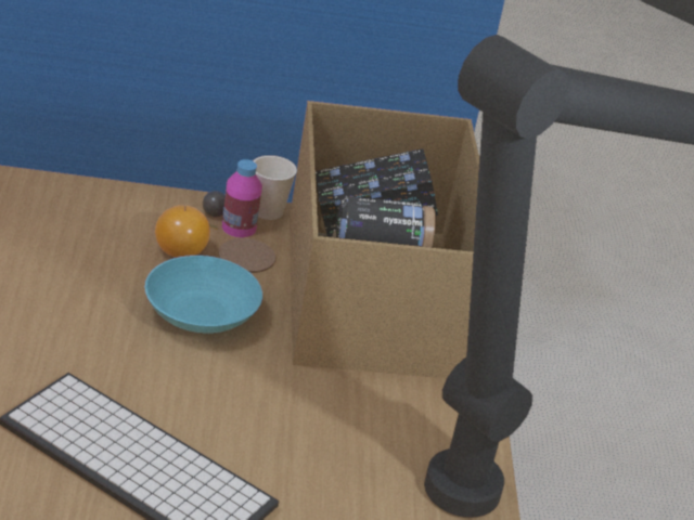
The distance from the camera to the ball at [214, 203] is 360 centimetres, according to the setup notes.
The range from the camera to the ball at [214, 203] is 360 centimetres.
